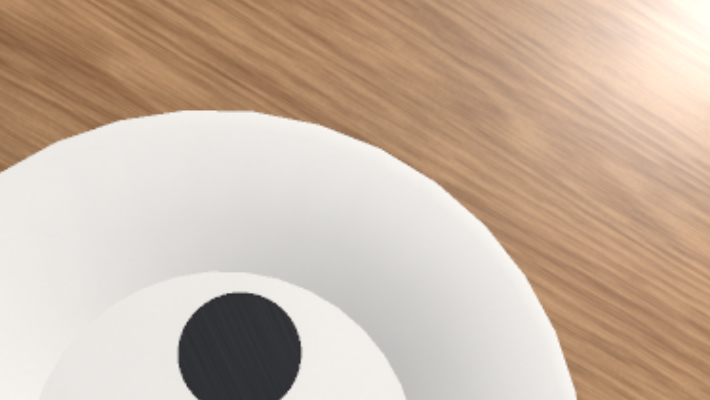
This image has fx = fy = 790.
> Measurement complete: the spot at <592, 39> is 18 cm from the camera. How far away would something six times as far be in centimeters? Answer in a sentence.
Going by the figure you gave, it's 108 cm.
